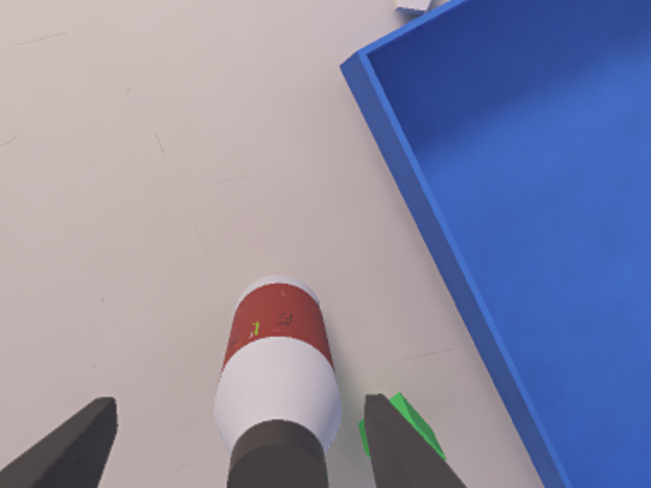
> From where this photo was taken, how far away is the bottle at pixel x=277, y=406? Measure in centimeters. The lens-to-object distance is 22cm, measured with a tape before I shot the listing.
22cm
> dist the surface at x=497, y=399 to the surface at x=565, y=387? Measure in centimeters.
5cm
